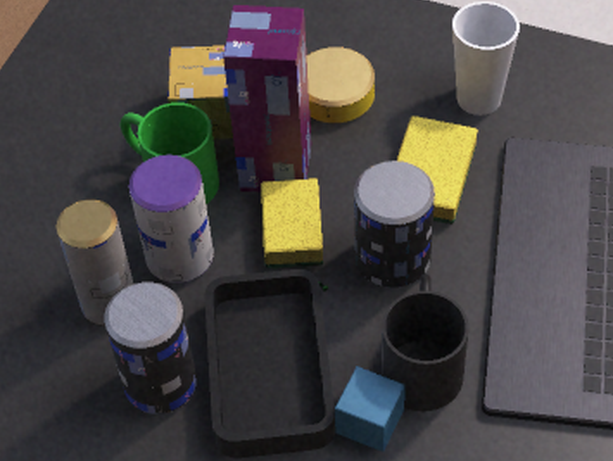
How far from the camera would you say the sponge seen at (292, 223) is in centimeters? 131.4 cm.
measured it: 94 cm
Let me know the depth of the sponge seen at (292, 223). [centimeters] 94 cm.
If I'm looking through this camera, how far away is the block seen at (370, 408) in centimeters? 83.8 cm.
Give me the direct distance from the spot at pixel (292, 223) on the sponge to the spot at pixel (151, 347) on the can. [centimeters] 17 cm.
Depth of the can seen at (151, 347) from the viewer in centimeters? 81.2 cm.
